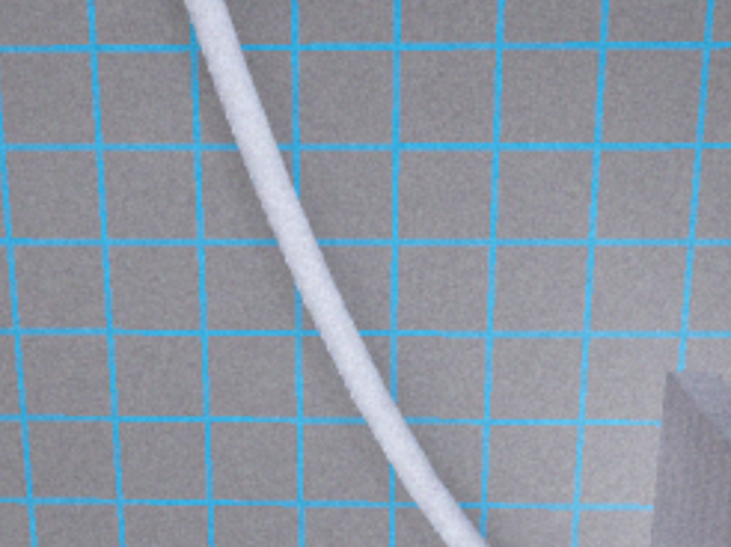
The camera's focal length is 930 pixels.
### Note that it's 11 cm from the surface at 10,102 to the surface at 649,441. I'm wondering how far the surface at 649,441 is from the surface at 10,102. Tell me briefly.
11 cm

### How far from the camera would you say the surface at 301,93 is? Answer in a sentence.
The camera is 13 cm from the surface at 301,93.

